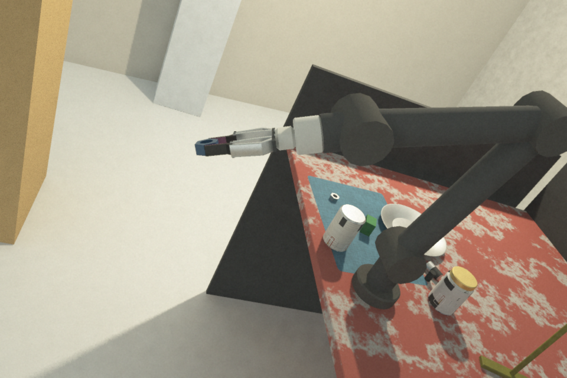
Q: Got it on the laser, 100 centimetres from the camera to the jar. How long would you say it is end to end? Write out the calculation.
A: Distance = 100.0 cm (given)
Edge pixels: (435, 309), (469, 272)
Span in pixels = sqrt((469 - 435)**2 + (309 - 272)**2) = 50 px
Focal length ~ 470 px
True span = distance * span in pixels / focal length = 100.0 * 50 / 470 = 10.6 cm
